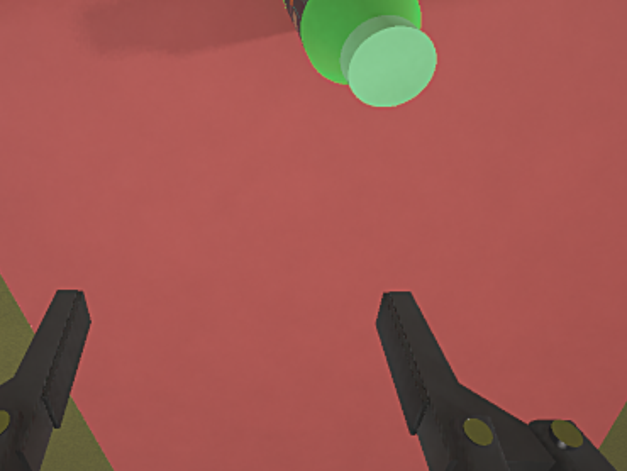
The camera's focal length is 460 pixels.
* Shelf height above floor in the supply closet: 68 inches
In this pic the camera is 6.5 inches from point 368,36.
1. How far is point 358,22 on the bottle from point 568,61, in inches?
It comes to 9 inches.
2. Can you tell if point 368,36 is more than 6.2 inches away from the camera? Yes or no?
Yes
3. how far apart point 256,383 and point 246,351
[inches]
I get 2.4 inches.
